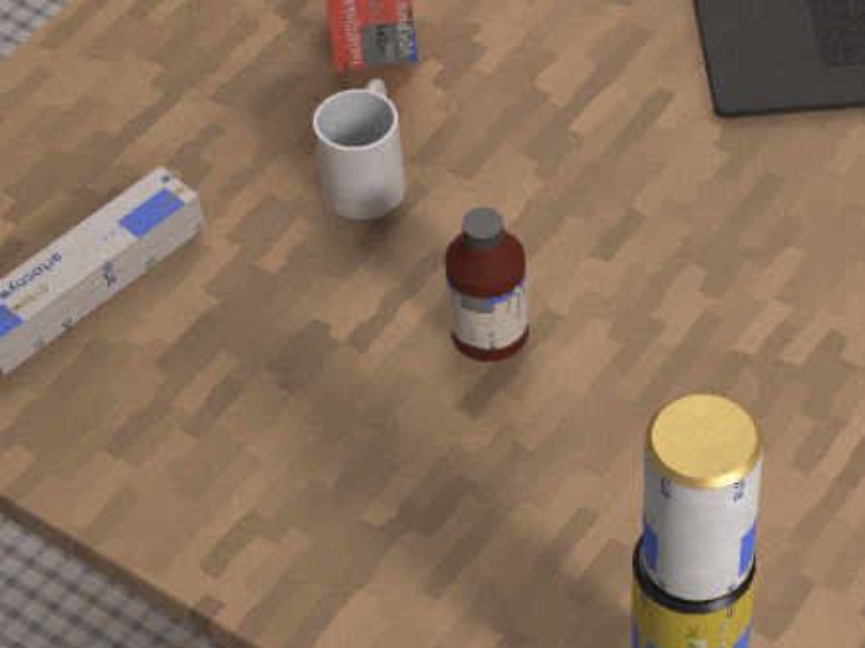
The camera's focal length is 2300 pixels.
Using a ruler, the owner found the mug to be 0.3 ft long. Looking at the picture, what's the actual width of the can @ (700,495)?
0.2 ft
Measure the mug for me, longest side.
0.3 ft
